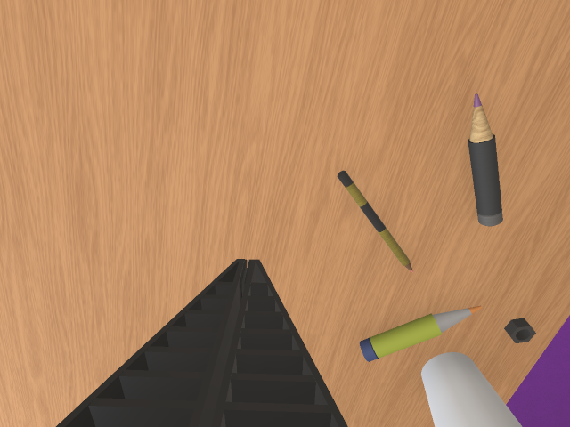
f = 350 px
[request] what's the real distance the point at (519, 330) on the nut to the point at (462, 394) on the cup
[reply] 7.8 cm
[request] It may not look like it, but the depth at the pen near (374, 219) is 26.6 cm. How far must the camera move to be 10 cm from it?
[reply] 16.6 cm
